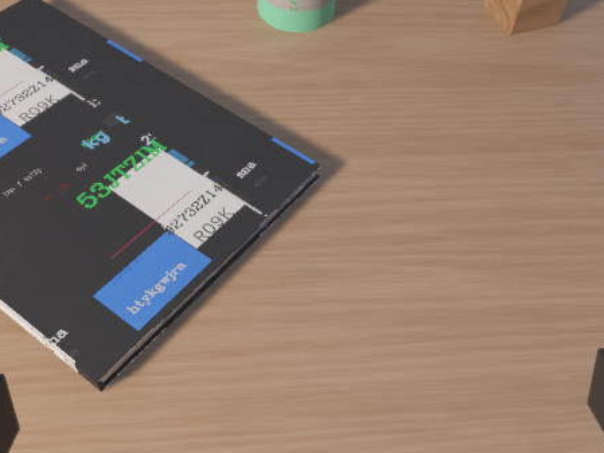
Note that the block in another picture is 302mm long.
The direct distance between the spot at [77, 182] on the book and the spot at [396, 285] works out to 158mm.
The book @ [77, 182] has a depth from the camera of 329mm.
